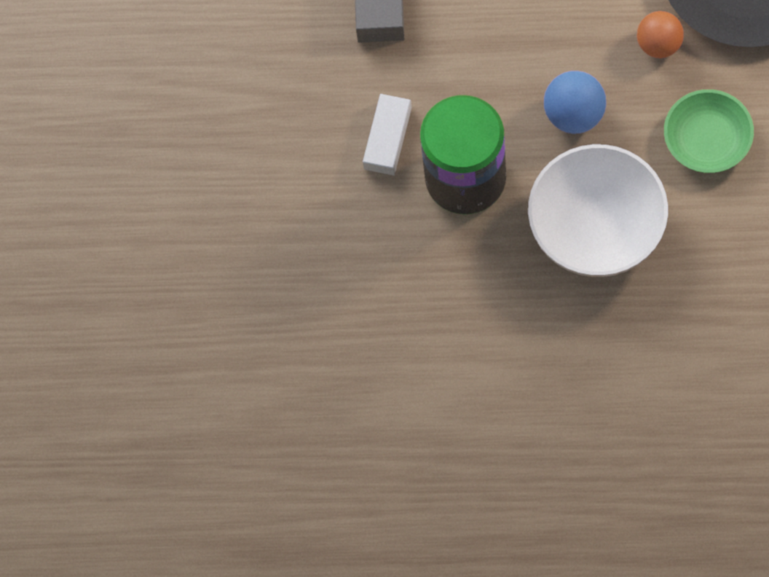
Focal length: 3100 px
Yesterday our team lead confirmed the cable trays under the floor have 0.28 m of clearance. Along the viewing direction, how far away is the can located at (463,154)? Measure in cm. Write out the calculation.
Actual span ≈ 7.2 cm
Edges: (422, 156), (504, 152)
Apparent span = sqrt((504 - 422)^2 + (156 - 152)^2) = 82 px
Distance from the camera = focal length * actual span / apparent span = 3100 * 7.2 / 82 = 272.2 cm
